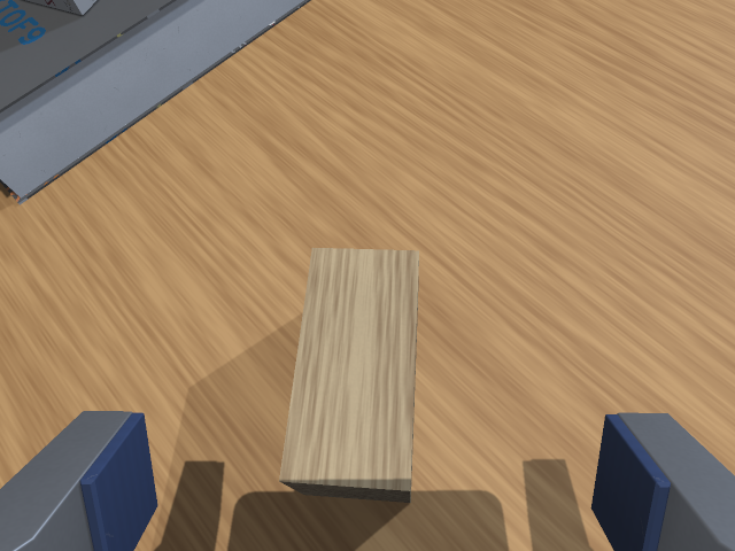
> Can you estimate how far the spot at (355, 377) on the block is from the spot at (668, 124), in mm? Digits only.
159
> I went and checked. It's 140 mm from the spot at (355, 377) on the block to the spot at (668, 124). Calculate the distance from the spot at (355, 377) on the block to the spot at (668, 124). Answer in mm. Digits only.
140
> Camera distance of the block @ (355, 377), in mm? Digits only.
118
